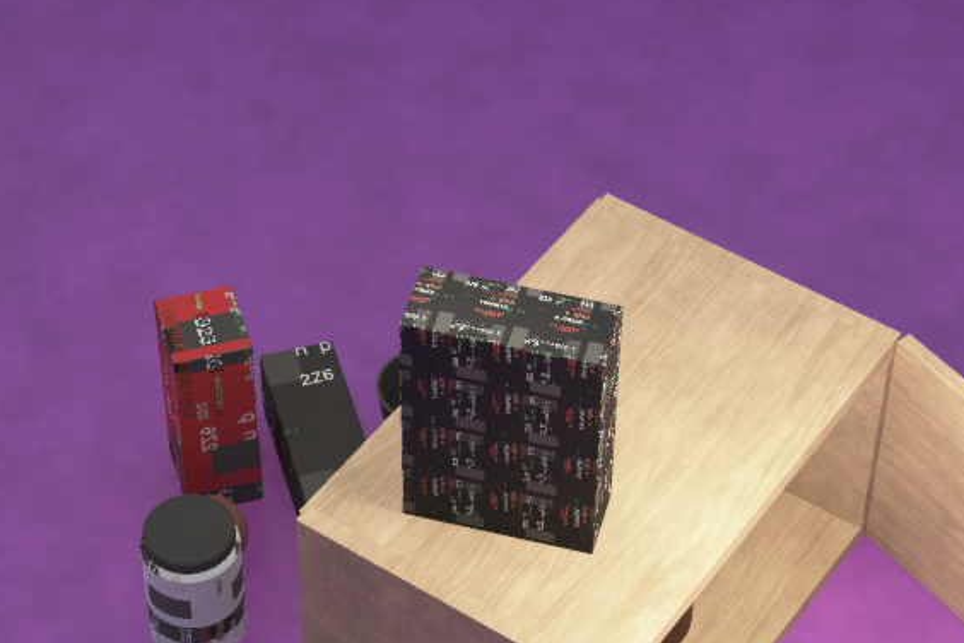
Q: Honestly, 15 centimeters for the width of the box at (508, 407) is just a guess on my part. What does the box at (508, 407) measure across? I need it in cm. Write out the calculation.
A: Depth ≈ 206.0 cm
Opposite edges: (401, 389), (614, 431)
Span in pixels = √((614 − 401)² + (431 − 389)²) = 217 px
Focal length ≈ 2830 px
Actual span = depth × span in pixels / focal length = 206.0 × 217 / 2830 = 15.8 cm
